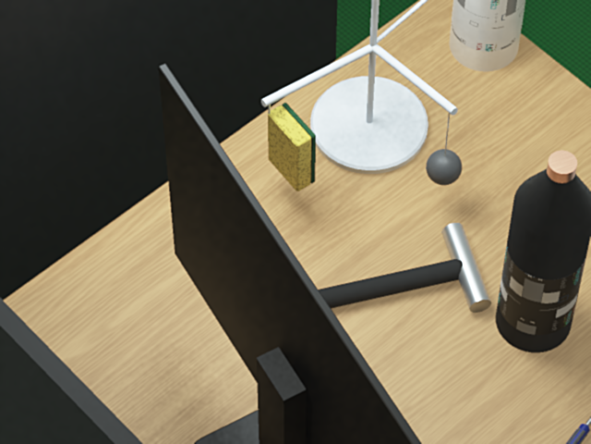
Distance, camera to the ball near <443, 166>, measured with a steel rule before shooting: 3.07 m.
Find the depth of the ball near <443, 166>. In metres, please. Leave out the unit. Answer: 3.07
